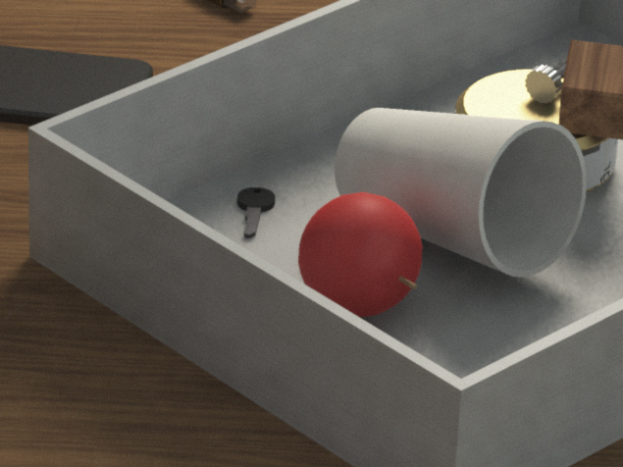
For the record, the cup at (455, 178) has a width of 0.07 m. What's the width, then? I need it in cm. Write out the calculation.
Real size ≈ 7.0 cm, as given
Answer: 7.0 cm
